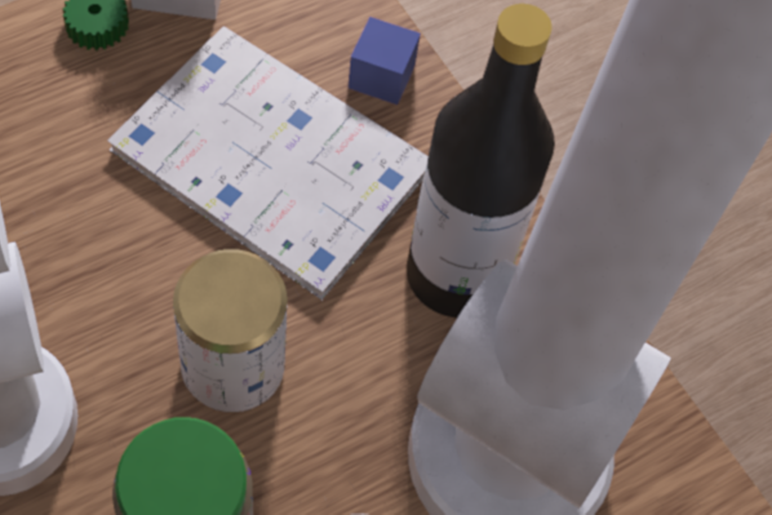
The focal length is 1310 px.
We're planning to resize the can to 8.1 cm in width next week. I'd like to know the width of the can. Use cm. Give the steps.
Depth ≈ 84.1 cm
Edge pixels: (176, 330), (285, 330)
Size in the image = 285 − 176 = 109 px
Real size = depth × size in the image / focal length = 84.1 × 109 / 1310 = 7.0 cm
